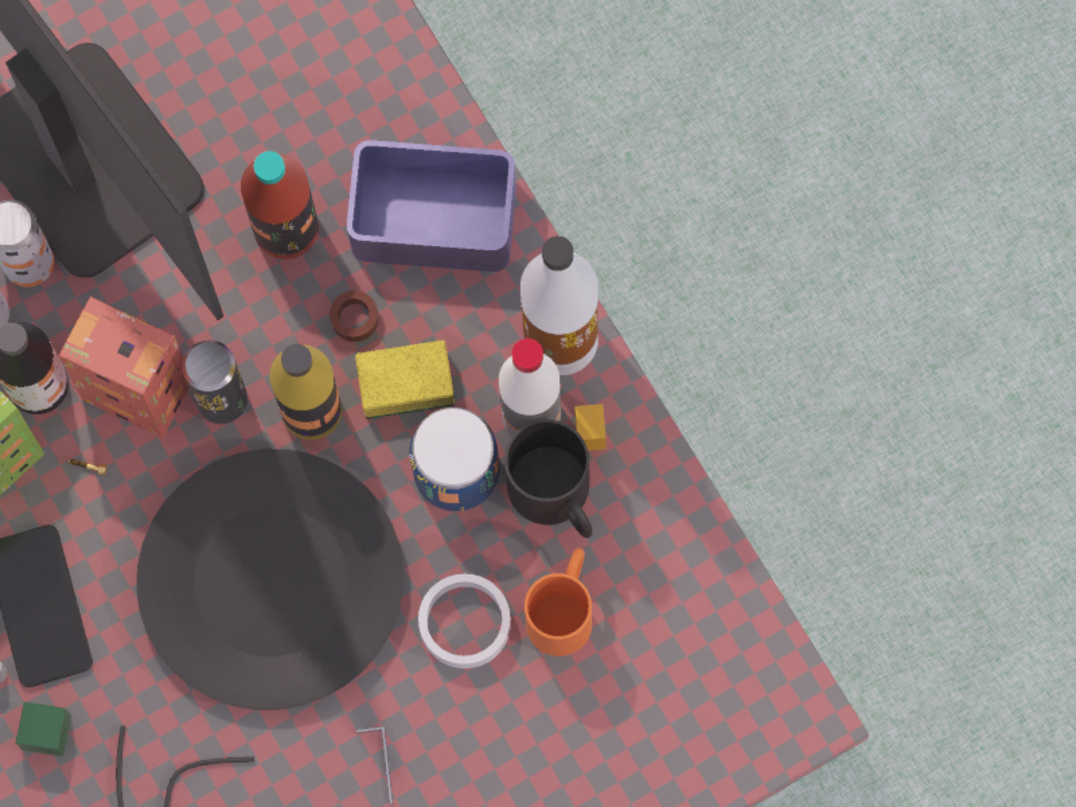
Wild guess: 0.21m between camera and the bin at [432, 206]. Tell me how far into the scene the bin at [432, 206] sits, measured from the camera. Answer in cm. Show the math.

Physical size ≈ 17.0 cm
Edge pixels: (350, 199), (512, 212)
Apparent size = √((512 - 350)² + (212 - 199)²) = 163 px
Focal length ≈ 3560 px
Depth = focal length × physical size / apparent size = 3560 × 17.0 / 163 = 371.3 cm
